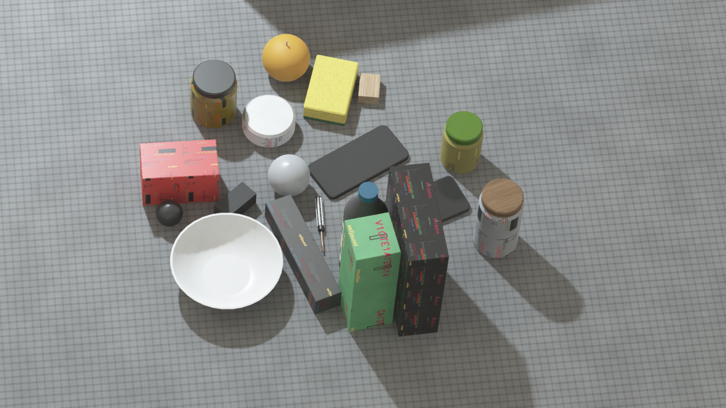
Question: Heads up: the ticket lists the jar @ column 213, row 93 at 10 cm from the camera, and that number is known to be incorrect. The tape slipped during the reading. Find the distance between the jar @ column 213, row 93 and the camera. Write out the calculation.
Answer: Actual size ≈ 11.3 cm
Endpoints: (212, 128), (214, 59)
Size in pixels = sqrt((214 - 212)^2 + (128 - 59)^2) = 69 px
Focal length ≈ 2940 px
Distance = focal length * actual size / size in pixels = 2940 * 11.3 / 69 = 481.5 cm
